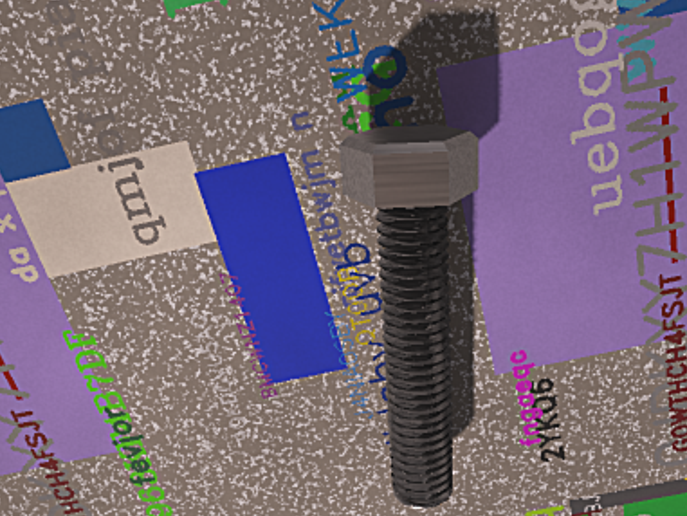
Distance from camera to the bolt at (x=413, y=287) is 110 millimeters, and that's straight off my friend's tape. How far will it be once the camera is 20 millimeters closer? 90 millimeters.
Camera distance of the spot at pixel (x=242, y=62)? ~114 millimeters.
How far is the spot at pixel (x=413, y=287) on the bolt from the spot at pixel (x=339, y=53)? ~40 millimeters.
